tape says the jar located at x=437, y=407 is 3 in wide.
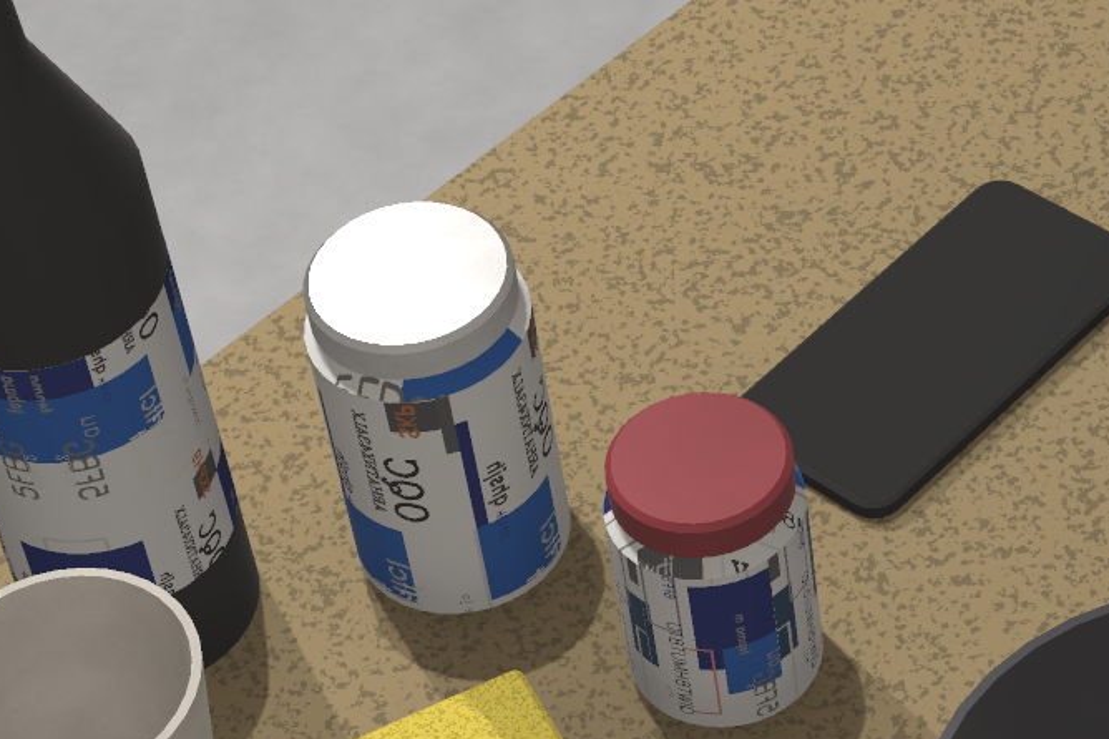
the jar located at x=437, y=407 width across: 3 in
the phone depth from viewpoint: 53.3 in
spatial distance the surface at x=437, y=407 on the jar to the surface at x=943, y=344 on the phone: 8.9 in
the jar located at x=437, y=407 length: 5.9 in
